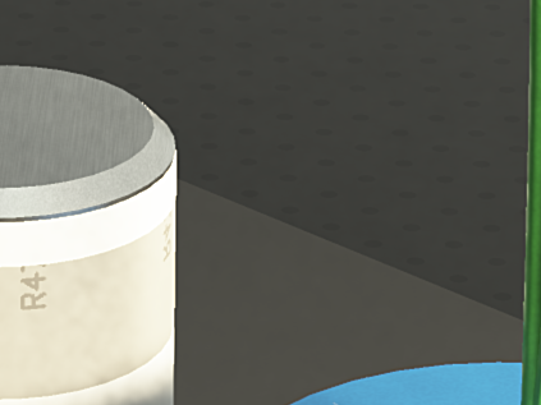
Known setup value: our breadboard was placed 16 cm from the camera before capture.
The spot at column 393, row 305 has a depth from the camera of 105 cm.
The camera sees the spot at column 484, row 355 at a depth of 103 cm.
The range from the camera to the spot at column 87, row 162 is 82 cm.
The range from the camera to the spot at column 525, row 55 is 347 cm.
